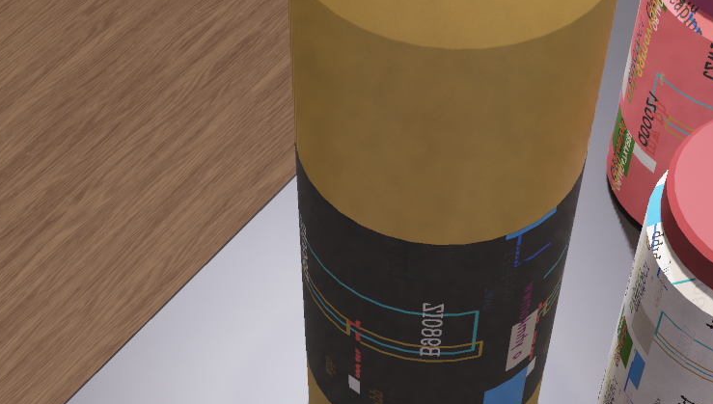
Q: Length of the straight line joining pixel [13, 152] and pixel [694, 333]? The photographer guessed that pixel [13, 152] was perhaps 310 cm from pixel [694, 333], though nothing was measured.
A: Estimated: 144.6 cm.
